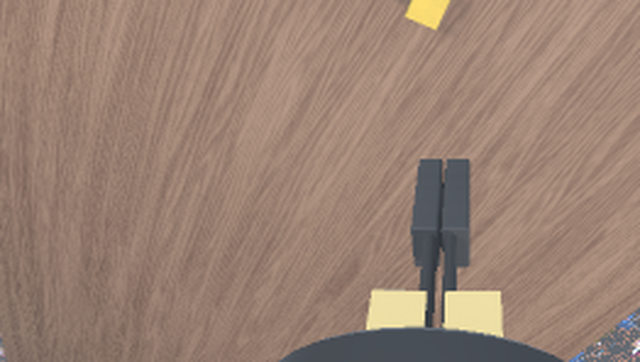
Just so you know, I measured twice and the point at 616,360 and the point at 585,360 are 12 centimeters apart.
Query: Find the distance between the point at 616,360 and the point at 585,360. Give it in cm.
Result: 12 centimeters.
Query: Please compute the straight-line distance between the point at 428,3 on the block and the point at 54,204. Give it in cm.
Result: 49 centimeters.
